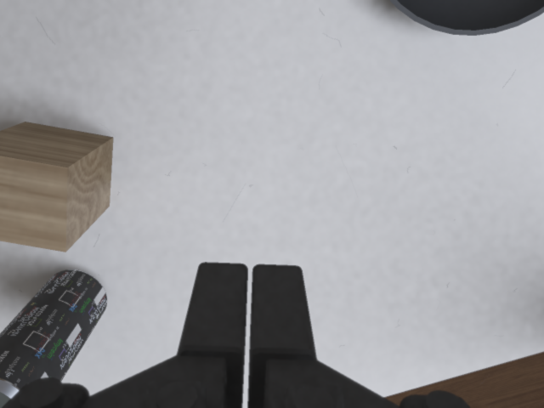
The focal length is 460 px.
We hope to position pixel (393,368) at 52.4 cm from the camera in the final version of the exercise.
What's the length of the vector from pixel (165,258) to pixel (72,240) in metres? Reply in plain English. A straight line from pixel (165,258) to pixel (72,240) would be 0.095 m long.
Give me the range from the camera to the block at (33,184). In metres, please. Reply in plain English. The camera sees the block at (33,184) at a depth of 0.273 m.
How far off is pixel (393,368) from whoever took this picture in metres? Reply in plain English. The distance between the lens and pixel (393,368) is 0.416 m.
